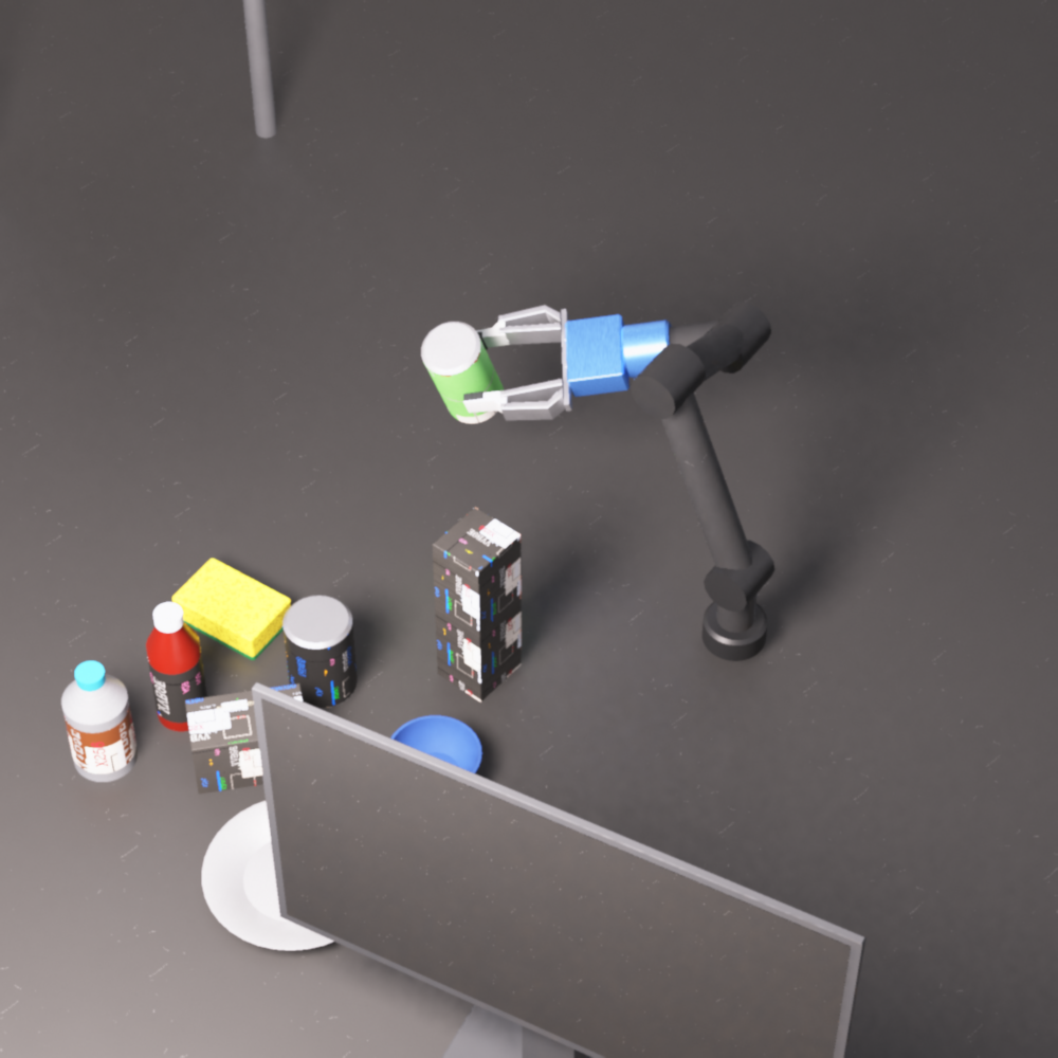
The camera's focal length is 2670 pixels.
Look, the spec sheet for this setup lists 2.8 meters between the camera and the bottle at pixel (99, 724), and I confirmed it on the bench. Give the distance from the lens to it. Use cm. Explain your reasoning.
Depth ≈ 280.0 cm (given)
No estimate is needed, so the answer is 280.0 cm.
